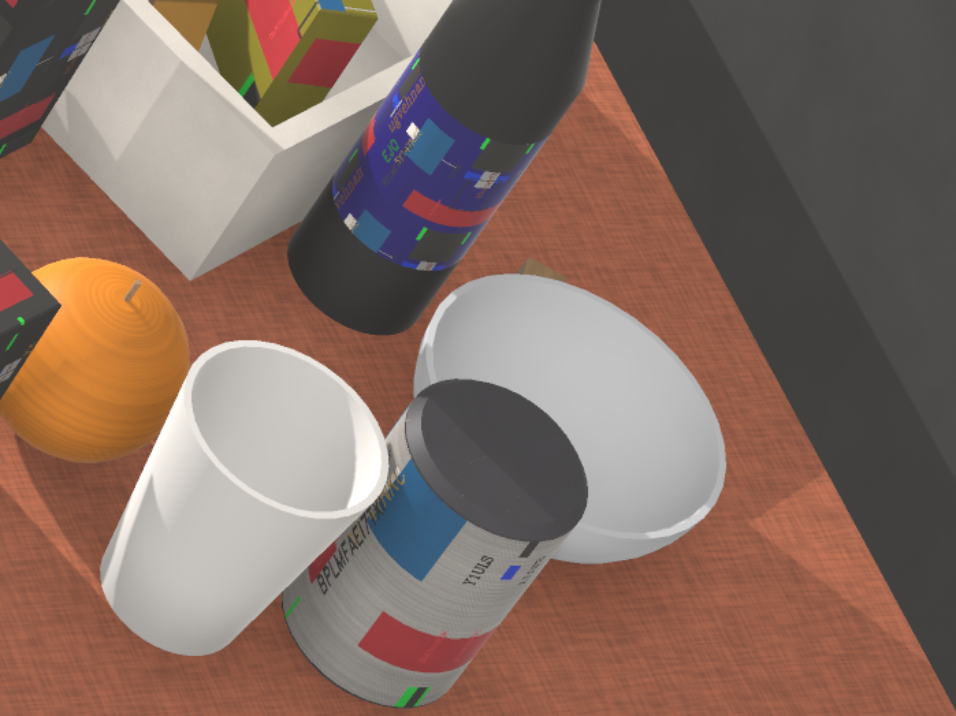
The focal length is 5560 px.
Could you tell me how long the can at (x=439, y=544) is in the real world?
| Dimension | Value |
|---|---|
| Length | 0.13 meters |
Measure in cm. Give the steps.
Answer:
True size = 13.0 cm (your figure)
So the length is 13.0 cm.
